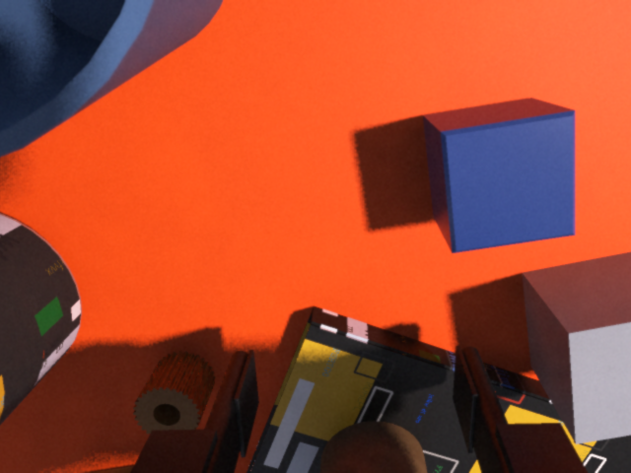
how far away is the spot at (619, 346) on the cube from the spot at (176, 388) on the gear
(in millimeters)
140 mm
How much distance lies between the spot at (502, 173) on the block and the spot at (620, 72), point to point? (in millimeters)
61 mm
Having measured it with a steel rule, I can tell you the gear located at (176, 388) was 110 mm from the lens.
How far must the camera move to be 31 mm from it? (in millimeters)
79 mm
